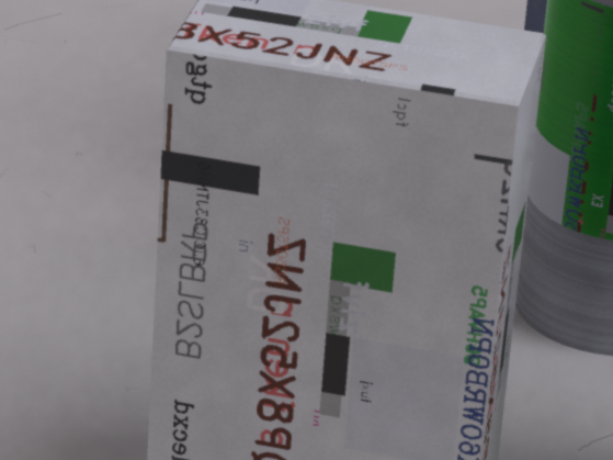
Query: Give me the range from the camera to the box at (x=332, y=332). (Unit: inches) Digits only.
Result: 30.3
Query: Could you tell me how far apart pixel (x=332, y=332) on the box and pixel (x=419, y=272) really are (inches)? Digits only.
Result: 1.1
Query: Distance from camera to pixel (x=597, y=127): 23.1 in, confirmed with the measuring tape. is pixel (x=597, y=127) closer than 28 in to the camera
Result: Yes.
